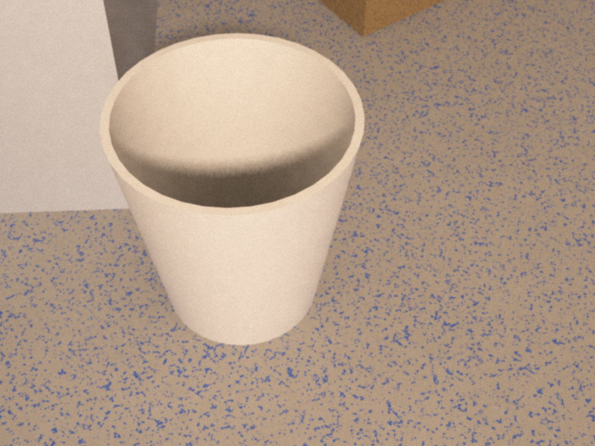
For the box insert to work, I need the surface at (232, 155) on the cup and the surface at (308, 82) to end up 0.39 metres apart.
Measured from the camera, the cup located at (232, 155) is 0.344 metres away.
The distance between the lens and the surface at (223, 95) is 0.325 metres.
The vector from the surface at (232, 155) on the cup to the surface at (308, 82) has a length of 0.05 metres.
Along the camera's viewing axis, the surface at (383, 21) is 0.458 metres out.
